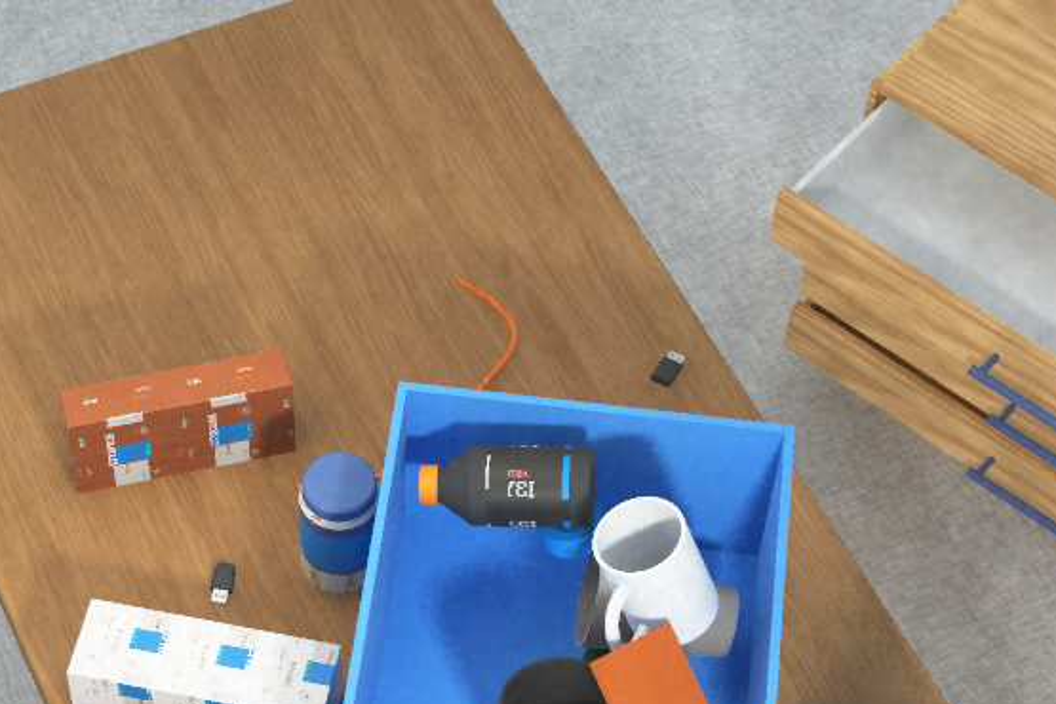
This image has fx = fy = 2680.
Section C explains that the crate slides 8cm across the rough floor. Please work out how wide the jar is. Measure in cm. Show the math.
Depth ≈ 205.1 cm
Endpoints: (299, 516), (372, 528)
Size in the image = sqrt((372 - 299)^2 + (528 - 516)^2) = 74 px
Real size = depth * size in the image / focal length = 205.1 * 74 / 2680 = 5.7 cm
